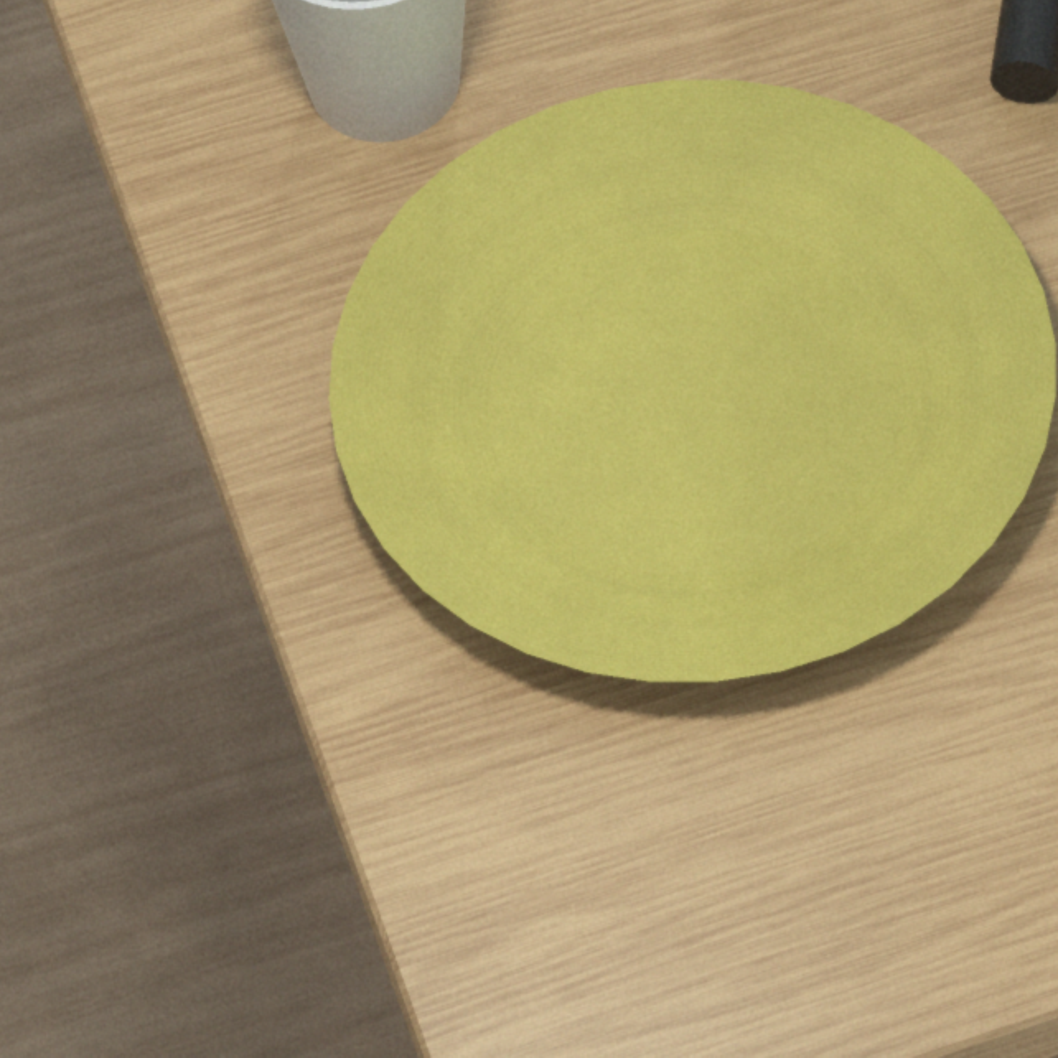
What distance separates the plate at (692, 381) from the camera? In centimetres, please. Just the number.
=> 197
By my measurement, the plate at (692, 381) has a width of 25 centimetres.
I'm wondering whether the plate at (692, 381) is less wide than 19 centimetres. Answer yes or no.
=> No.
